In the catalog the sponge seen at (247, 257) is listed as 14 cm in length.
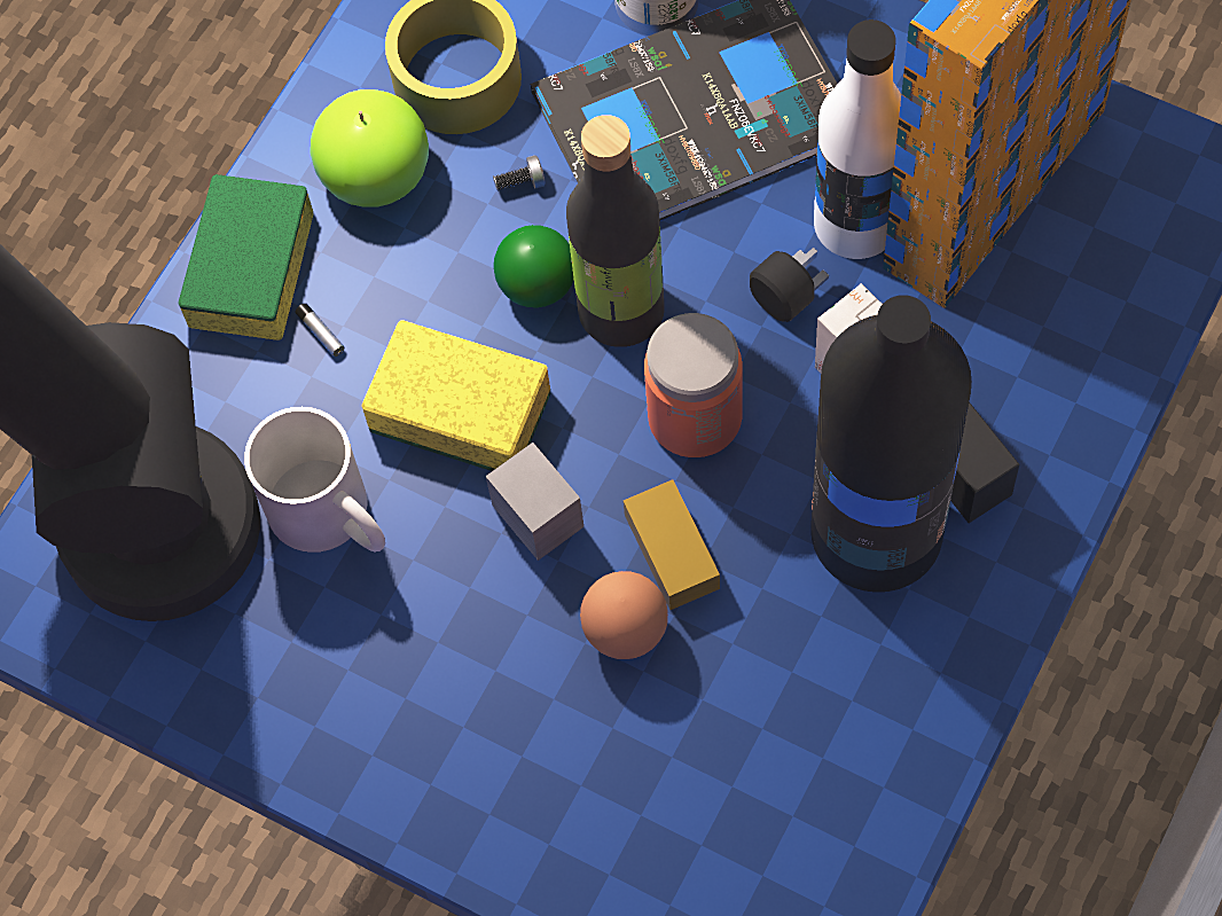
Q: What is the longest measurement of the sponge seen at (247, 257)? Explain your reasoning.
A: True size = 14.0 cm (from the question)
There's nothing to calculate: the length is 14.0 cm.
